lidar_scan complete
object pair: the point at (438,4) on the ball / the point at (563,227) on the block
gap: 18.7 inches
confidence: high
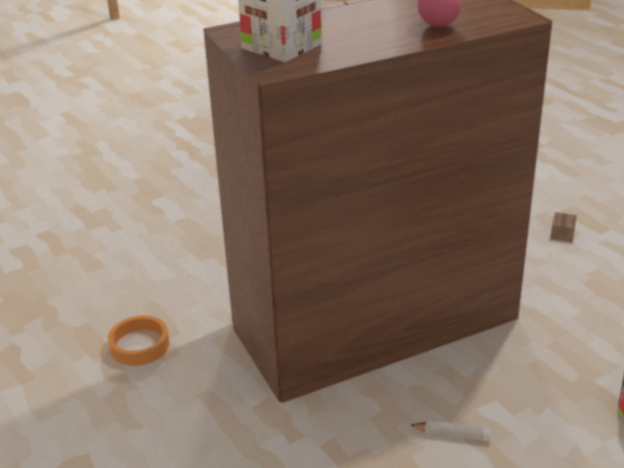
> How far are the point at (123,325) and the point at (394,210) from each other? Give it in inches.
14.8 inches
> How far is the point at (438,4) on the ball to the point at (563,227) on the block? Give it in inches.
18.7 inches
